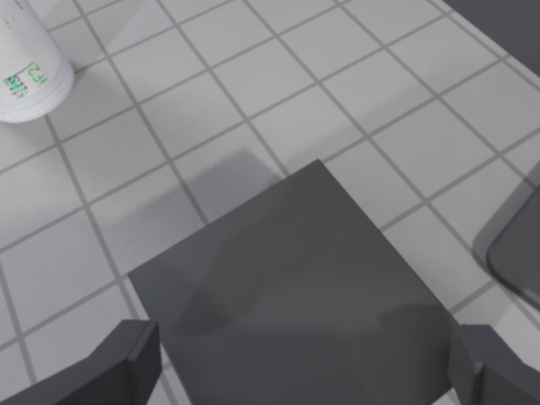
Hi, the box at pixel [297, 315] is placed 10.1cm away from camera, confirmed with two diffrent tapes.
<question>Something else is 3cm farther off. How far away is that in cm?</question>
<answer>13.1cm</answer>
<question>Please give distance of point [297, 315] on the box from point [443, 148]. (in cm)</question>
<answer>about 8.4cm</answer>
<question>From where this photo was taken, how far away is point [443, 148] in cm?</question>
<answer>about 15.3cm</answer>
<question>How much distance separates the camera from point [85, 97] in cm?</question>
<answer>about 18.4cm</answer>
